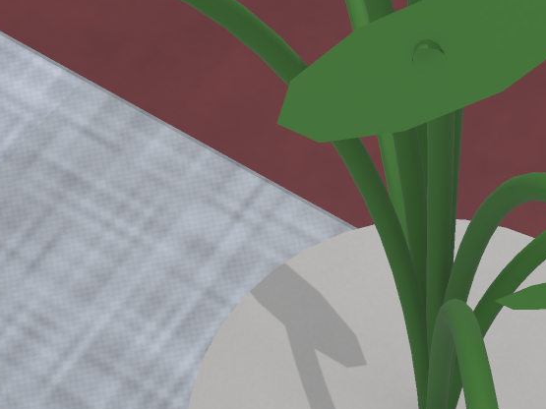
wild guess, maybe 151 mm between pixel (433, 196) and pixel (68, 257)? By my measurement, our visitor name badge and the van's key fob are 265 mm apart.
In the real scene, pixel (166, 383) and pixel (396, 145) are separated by 208 mm, point to point.
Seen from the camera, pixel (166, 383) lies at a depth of 532 mm.
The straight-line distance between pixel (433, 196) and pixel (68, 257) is 235 mm.
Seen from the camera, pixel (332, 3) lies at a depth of 1721 mm.
